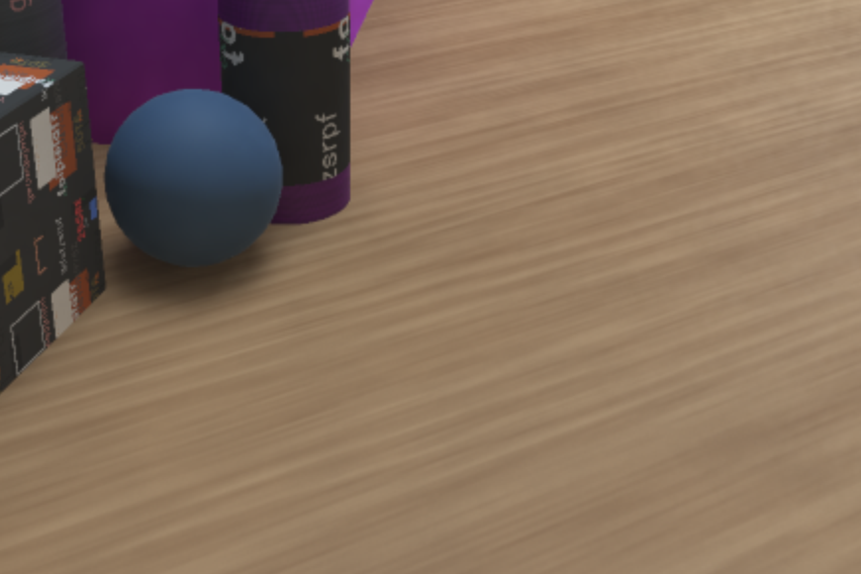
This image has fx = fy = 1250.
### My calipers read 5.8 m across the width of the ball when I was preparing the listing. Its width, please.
I think there's been a mix-up: it looks like 0.054 m, not 5.8 m.

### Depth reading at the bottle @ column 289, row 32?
It's 0.401 m away.

